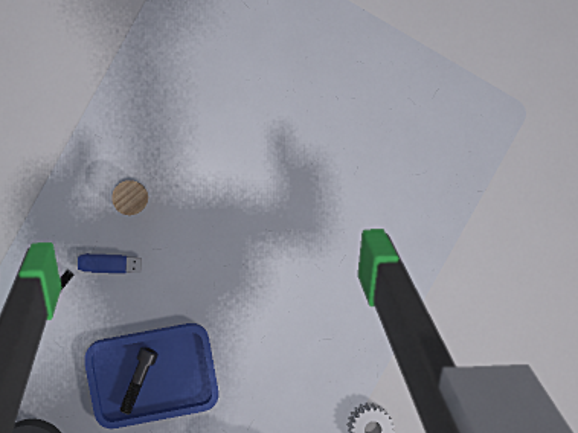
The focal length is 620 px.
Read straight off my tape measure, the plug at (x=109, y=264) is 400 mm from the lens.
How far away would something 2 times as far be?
Going by the figure you gave, it's 800 mm.

